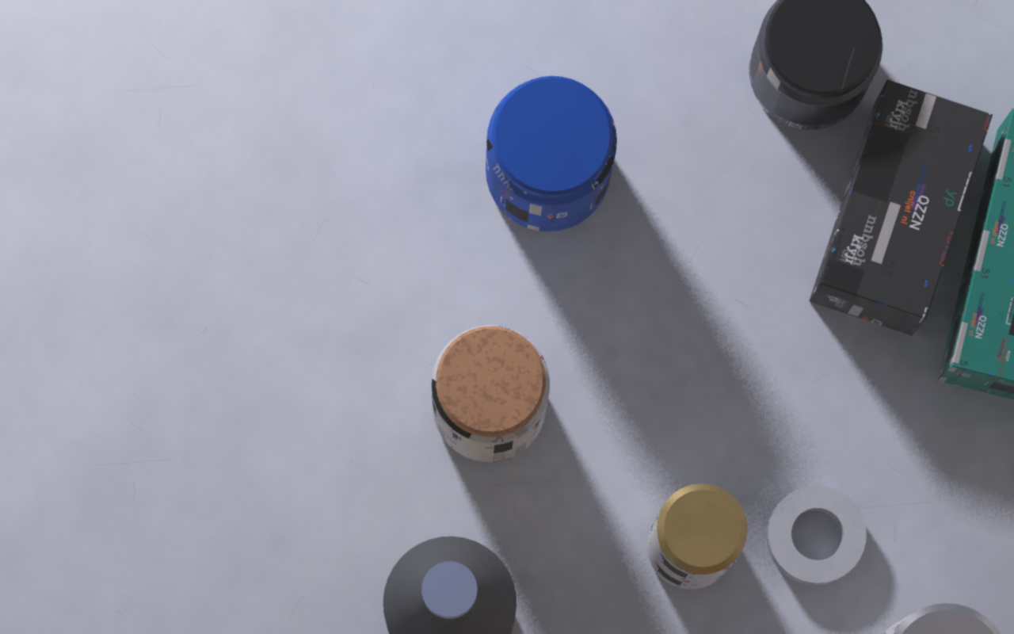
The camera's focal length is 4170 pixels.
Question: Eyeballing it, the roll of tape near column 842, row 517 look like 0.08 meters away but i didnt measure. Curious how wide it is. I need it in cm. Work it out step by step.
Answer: Depth ≈ 253.9 cm
Edges: (781, 570), (851, 500)
Size in pixels = √((851 − 781)² + (570 − 500)²) = 99 px
True size = depth × size in pixels / focal length = 253.9 × 99 / 4170 = 6.0 cm
